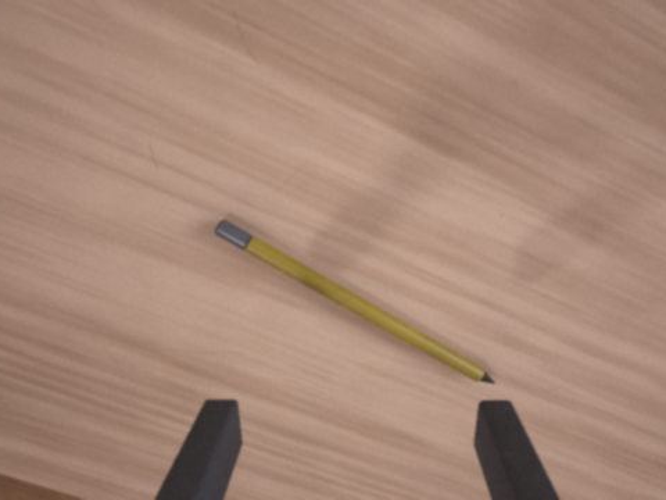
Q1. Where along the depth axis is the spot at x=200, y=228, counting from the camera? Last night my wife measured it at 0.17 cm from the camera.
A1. That 0.17 cm doesn't fit this picture. I'd estimate 0.17 m.

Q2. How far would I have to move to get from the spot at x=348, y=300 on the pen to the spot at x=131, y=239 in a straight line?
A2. About 0.09 m apart.

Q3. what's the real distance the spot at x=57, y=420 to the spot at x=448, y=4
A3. Close to 0.238 m.

